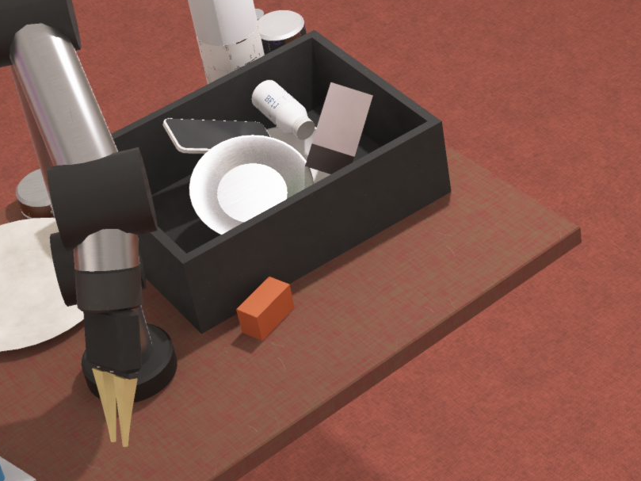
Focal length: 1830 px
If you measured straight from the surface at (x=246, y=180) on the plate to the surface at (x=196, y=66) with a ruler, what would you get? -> 184 cm.
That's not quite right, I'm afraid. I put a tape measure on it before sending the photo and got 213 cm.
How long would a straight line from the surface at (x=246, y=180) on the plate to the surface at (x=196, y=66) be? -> 213 cm.
